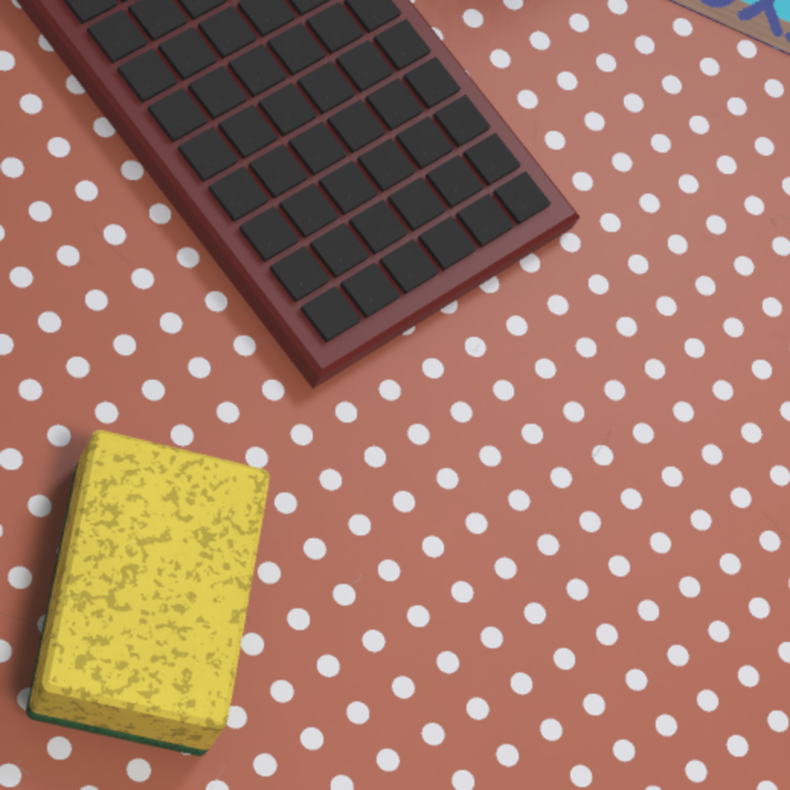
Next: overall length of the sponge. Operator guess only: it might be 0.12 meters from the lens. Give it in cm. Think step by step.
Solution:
Depth ~ 124.1 cm
Edges: (121, 739), (180, 449)
Span in pixels = sqrt((180 - 121)**2 + (739 - 449)**2) = 296 px
Focal length ~ 3600 px
Real span = depth * span in pixels / focal length = 124.1 * 296 / 3600 = 10.2 cm
